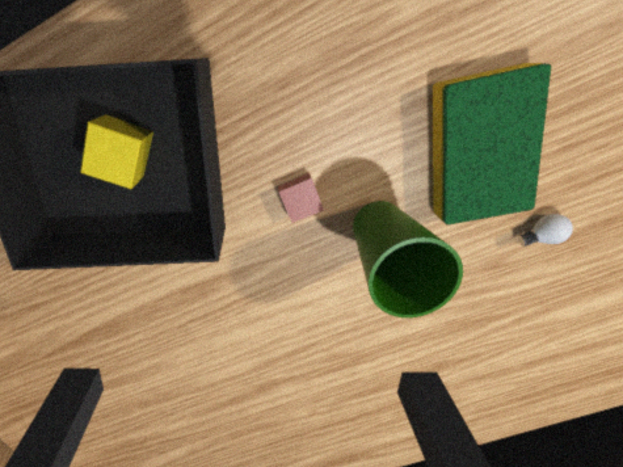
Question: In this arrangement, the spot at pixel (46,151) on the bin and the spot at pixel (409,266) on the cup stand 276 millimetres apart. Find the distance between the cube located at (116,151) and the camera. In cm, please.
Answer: The depth is 24.5 cm.

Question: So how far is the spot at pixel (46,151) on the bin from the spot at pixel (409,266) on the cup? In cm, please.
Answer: 27.6 cm, going by the figure you gave.

